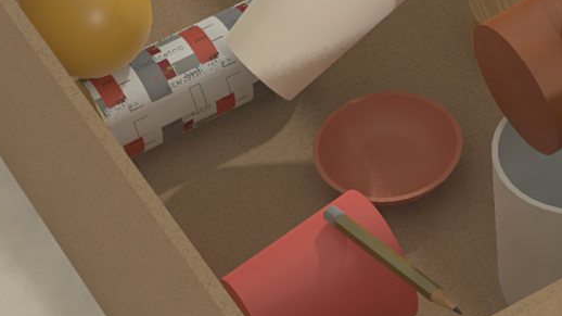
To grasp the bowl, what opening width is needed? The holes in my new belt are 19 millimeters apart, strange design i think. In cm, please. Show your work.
Distance ≈ 107.4 cm
Endpoints: (313, 148), (461, 148)
Size in the image = 461 - 313 = 148 px
Focal length ≈ 1930 px
Actual size = distance × size in the image / focal length = 107.4 × 148 / 1930 = 8.2 cm
